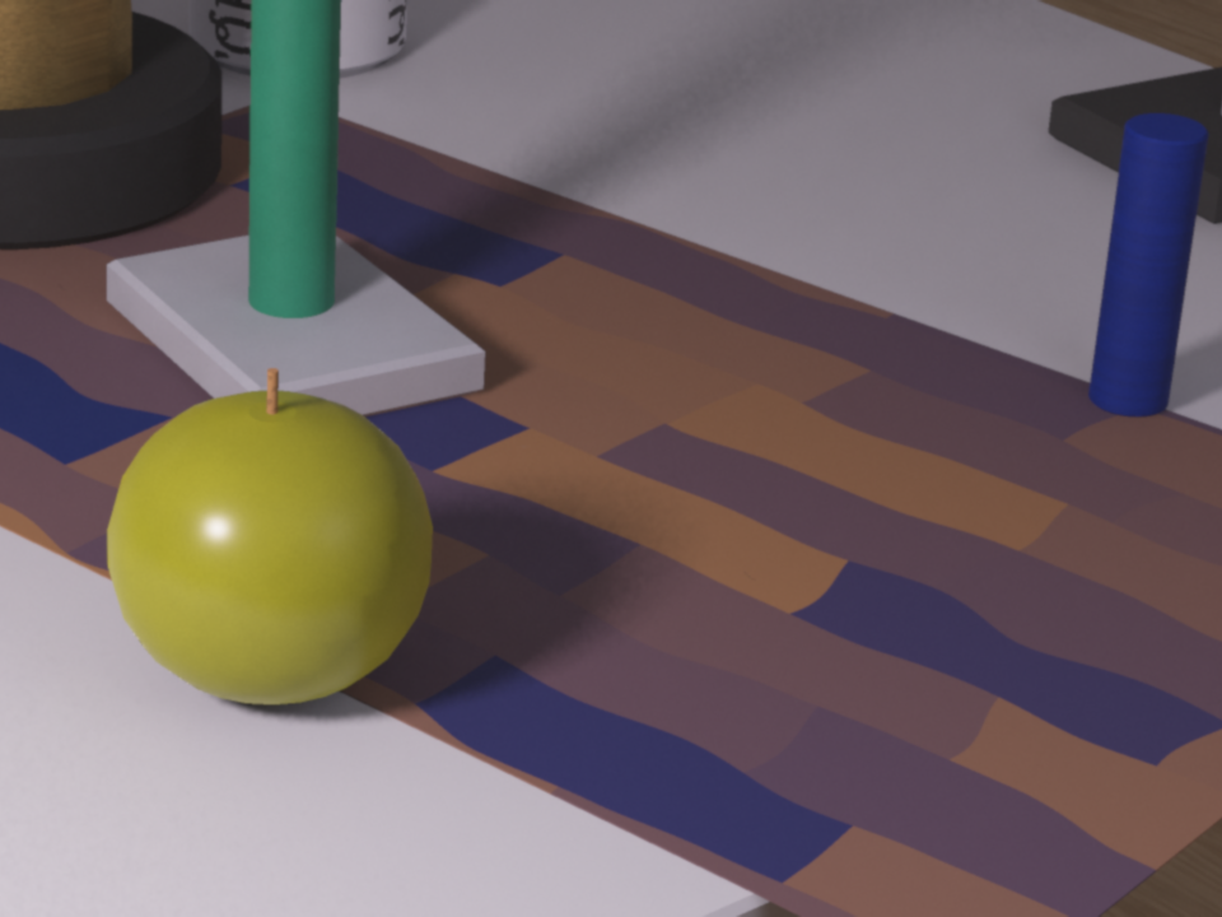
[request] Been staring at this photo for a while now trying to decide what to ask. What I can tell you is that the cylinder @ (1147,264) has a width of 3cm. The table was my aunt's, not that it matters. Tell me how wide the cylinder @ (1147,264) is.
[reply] 3cm
